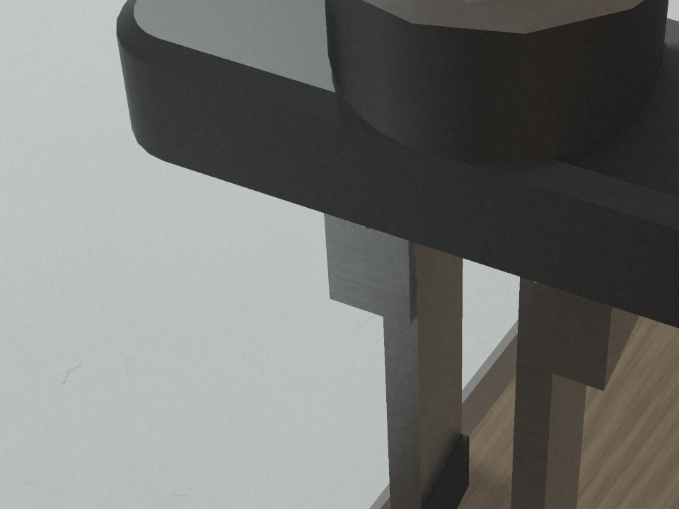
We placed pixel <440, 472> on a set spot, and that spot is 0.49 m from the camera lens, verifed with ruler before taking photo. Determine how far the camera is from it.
0.49 m.
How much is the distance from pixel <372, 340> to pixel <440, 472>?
About 0.17 m.
